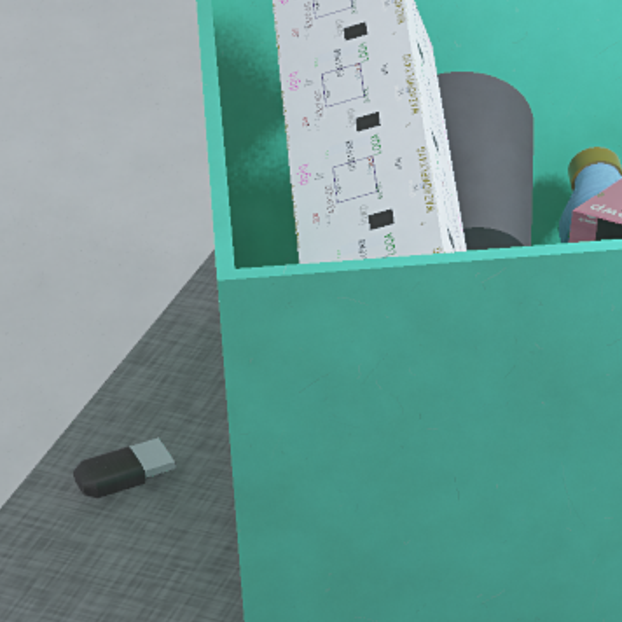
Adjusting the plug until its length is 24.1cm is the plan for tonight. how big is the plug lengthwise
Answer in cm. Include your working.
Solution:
Distance from the camera: about 126.0 cm
Opposite edges: (77, 483), (169, 454)
Size in the image = sqrt((169 - 77)^2 + (483 - 454)^2) = 96 px
Focal length: about 2380 px
Physical size = distance from the camera * size in the image / focal length = 126.0 * 96 / 2380 = 5.1 cm
